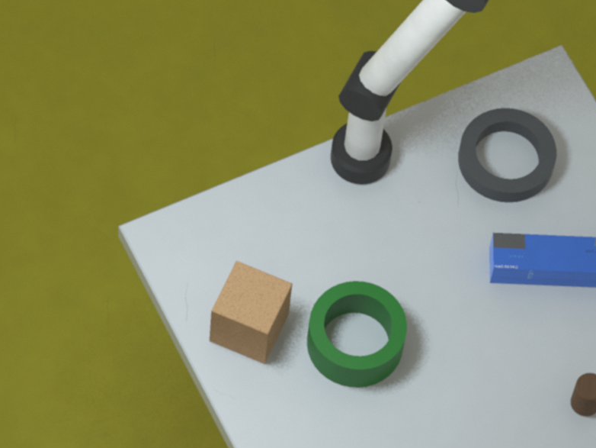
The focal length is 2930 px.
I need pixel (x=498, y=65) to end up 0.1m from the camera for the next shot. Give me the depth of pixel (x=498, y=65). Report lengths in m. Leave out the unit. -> 4.47
